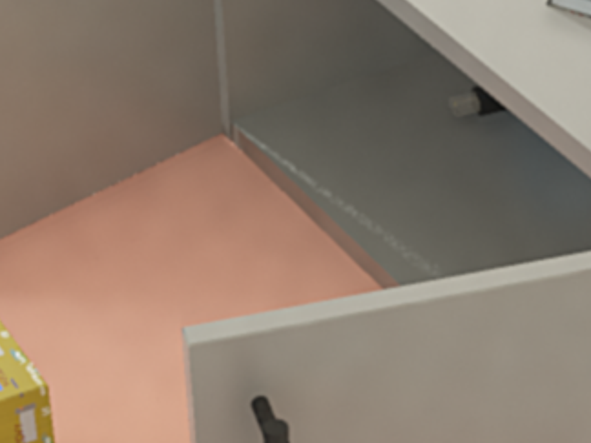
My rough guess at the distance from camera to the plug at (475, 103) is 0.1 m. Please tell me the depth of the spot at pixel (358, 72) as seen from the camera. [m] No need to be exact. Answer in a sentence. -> I'd estimate 1.7 m.
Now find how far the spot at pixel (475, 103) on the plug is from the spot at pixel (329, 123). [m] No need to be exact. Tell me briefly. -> Just about 0.1 m.
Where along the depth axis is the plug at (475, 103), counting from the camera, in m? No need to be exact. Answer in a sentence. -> It's roughly 1.6 m from the lens.
